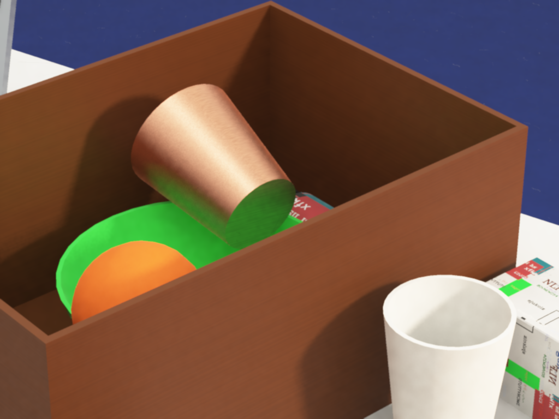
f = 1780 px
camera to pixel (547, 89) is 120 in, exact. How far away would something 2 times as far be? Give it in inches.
240 in
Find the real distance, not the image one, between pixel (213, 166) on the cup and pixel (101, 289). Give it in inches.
Approx. 7.1 in
